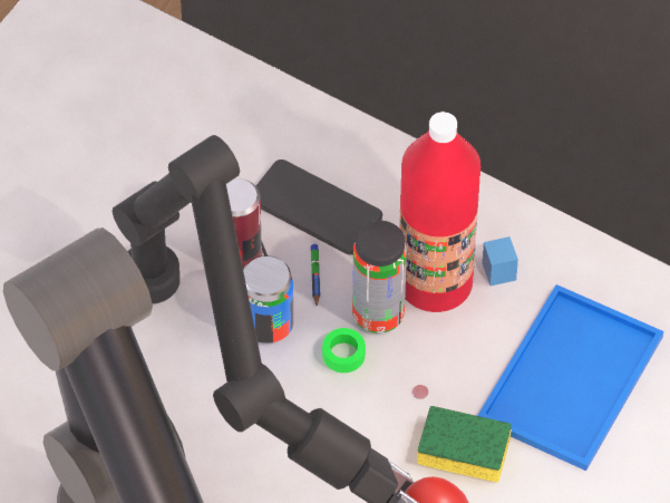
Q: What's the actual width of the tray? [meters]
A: 0.14 m.
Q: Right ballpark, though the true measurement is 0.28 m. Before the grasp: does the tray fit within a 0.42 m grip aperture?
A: Yes.
